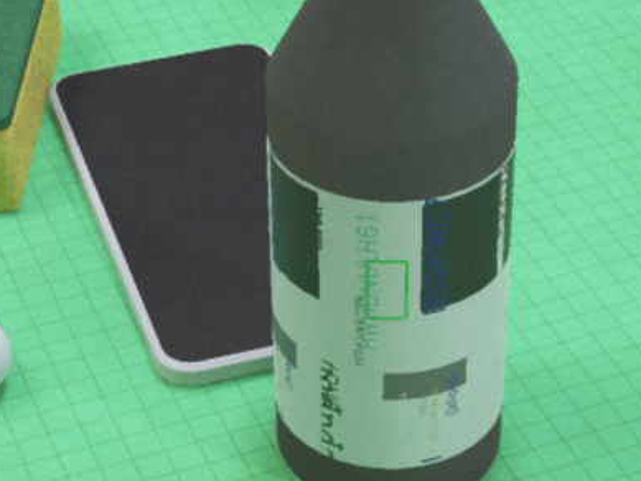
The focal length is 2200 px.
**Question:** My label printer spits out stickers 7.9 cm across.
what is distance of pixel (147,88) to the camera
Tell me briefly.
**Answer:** Looks like 72.2 cm.

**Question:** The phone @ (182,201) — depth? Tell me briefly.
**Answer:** About 67.2 cm from the camera.

